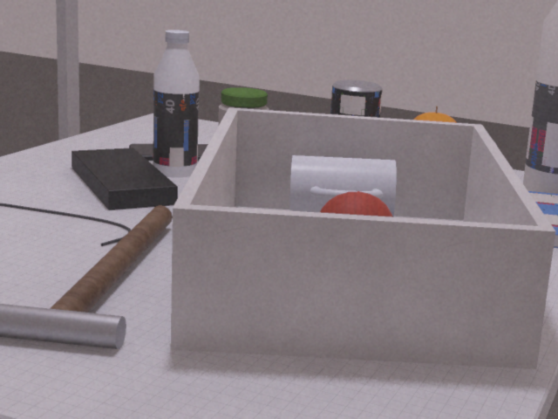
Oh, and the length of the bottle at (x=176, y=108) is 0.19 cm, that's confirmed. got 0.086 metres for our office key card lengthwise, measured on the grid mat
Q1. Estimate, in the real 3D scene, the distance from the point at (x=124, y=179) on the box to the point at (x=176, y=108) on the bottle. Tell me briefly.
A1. Around 0.134 metres, point to point.

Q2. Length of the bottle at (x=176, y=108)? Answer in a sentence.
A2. 0.19 cm can't be right. It looks like about 0.189 metres.

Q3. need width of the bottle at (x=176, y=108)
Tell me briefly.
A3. Around 0.057 metres across.

